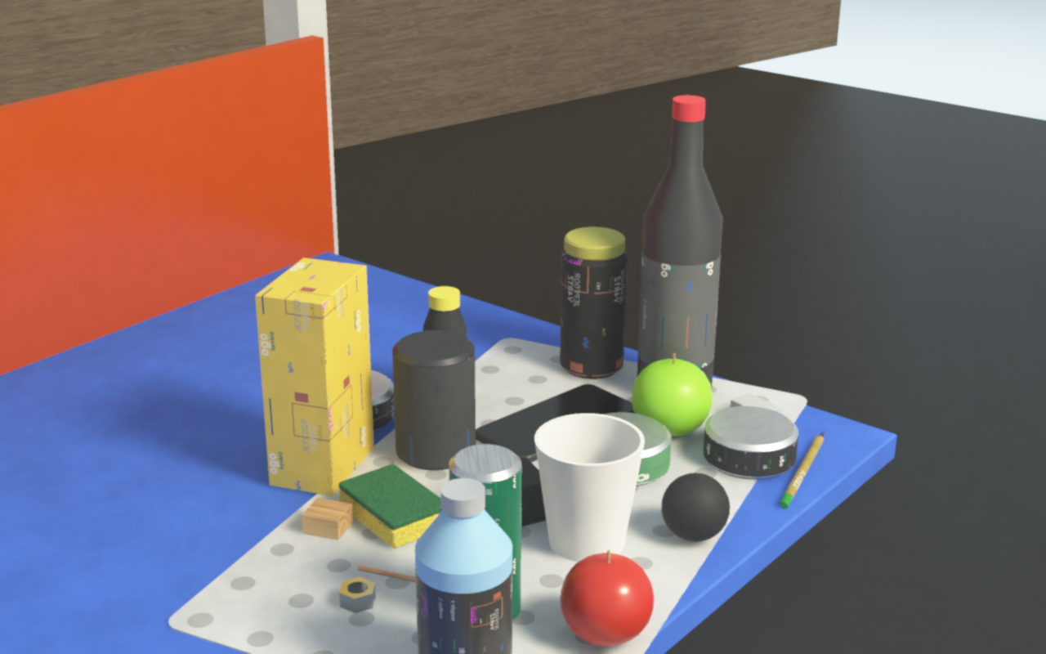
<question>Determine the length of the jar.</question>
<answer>6 in</answer>
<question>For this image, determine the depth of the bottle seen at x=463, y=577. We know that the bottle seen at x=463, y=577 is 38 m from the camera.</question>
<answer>I think there's been a mix-up: it looks like 38 in, not 38 m.</answer>
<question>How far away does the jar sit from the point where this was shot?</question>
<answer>57 in</answer>
